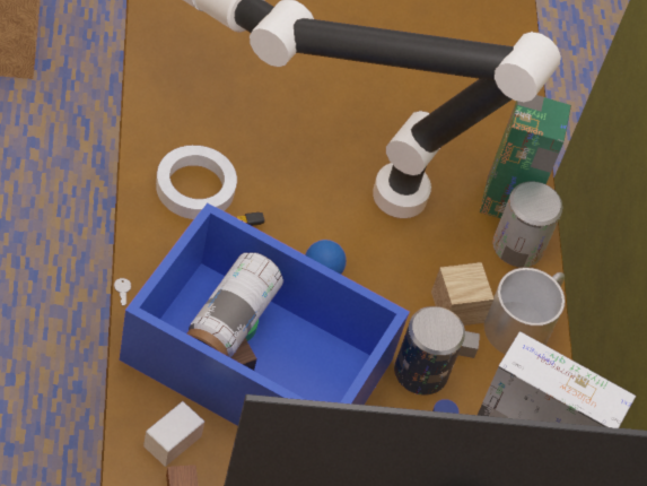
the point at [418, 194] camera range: 262 centimetres
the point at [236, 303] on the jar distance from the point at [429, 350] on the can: 25 centimetres
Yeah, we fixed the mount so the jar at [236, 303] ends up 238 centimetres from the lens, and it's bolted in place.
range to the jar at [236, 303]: 238 centimetres
